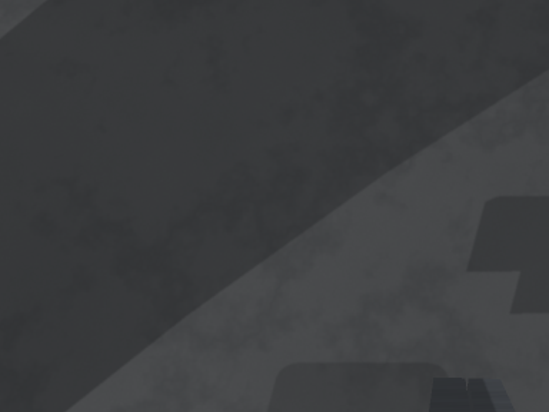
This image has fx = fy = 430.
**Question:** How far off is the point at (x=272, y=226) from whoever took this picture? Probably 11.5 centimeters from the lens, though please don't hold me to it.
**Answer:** approx. 13.6 centimeters

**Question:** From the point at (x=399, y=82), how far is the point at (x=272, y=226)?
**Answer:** approx. 6 centimeters

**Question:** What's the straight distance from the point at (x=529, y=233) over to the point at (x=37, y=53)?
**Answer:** approx. 16.6 centimeters

